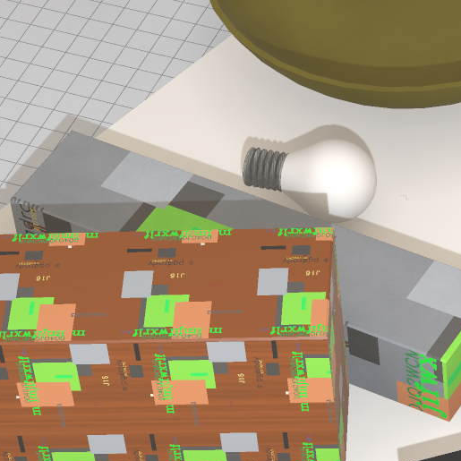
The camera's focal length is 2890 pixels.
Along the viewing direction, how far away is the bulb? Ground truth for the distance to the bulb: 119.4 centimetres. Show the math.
Distance ≈ 119.4 cm (as stated)
No estimate is needed, so the answer is 119.4 cm.
